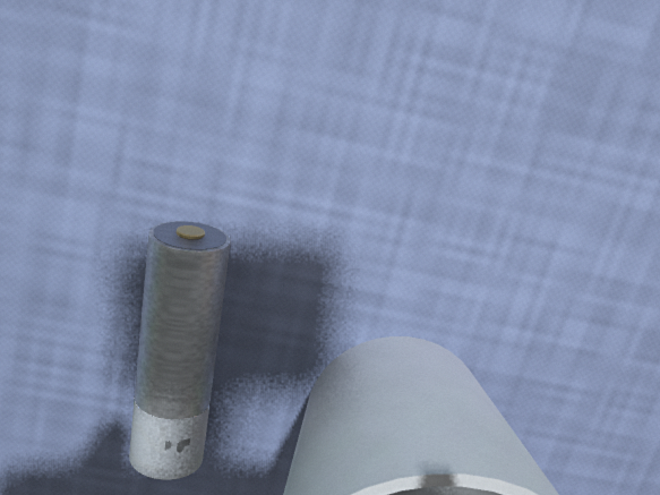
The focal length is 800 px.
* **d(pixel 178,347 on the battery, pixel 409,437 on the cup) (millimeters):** 69
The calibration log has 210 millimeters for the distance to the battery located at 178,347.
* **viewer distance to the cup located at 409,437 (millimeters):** 173
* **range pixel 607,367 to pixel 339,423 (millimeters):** 95
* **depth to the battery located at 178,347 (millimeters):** 210
